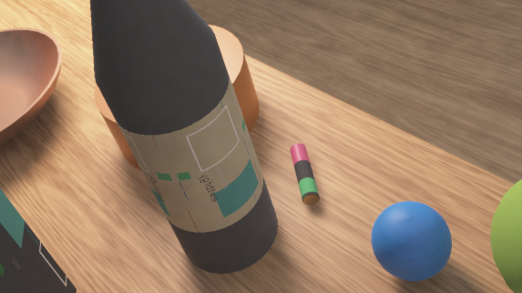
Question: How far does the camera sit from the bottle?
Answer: 0.269 meters

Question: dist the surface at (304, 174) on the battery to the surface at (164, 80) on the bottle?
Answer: 0.148 meters

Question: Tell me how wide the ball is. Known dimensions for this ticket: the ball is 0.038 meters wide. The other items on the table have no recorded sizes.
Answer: 0.038 meters

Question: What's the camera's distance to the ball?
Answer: 0.298 meters

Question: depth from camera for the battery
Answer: 0.38 meters

